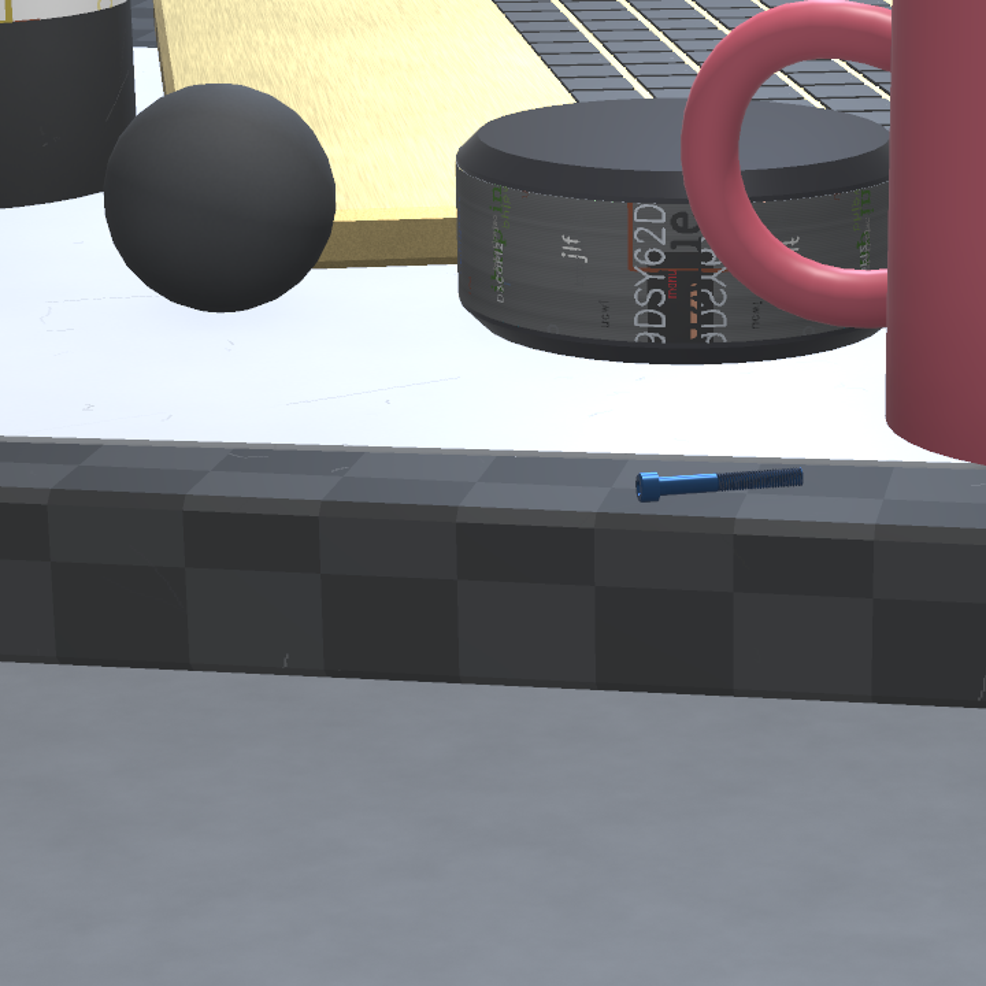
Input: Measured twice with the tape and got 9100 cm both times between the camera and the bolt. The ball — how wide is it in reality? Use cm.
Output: ~4.2 cm
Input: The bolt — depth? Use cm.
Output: Roughly 50.6 cm. The 9100 cm figure must have the wrong number or unit.
